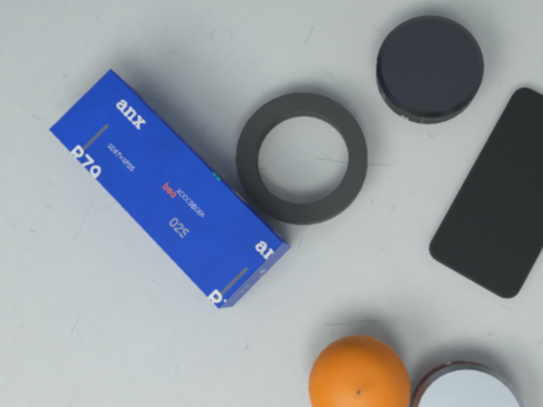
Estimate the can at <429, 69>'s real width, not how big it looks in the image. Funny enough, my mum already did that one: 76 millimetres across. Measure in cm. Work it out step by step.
Physical size ≈ 7.6 cm (as stated)
There's nothing to calculate: the width is 7.6 cm.
